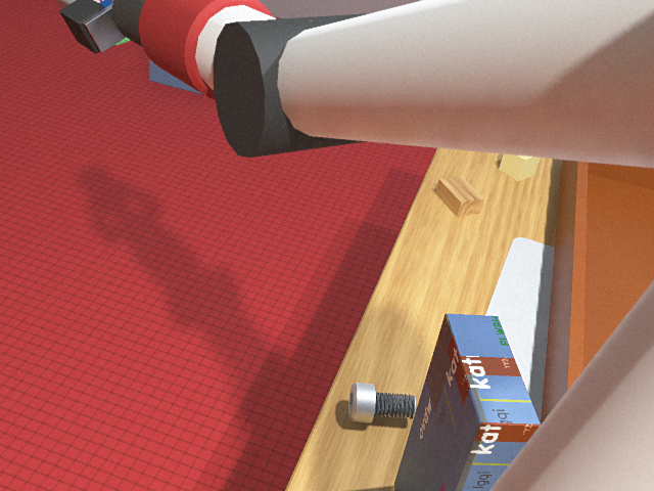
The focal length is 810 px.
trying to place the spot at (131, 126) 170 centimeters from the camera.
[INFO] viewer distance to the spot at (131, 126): 232.5 centimeters
